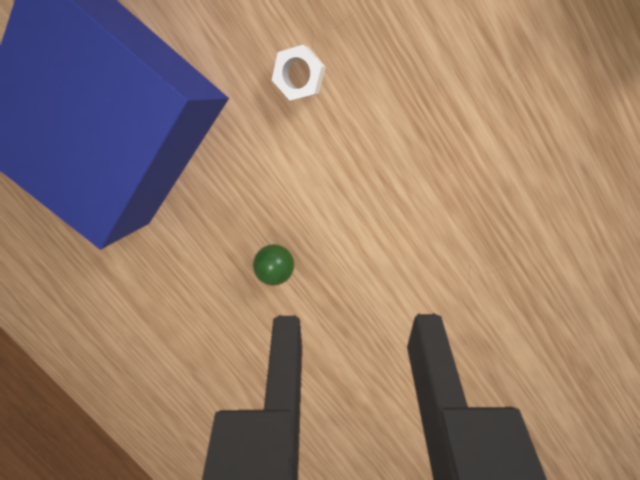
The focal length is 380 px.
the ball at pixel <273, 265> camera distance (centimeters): 36.6
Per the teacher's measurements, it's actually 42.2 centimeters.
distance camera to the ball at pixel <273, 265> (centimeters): 42.2
